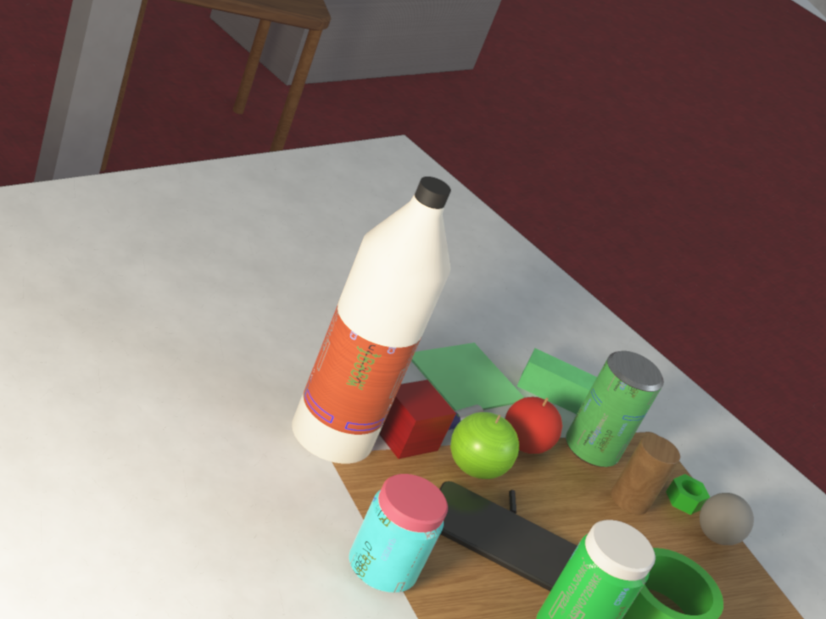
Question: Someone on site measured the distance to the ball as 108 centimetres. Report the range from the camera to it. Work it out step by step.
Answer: Distance from the camera = 108.0 cm, as given
Answer: 108.0 cm
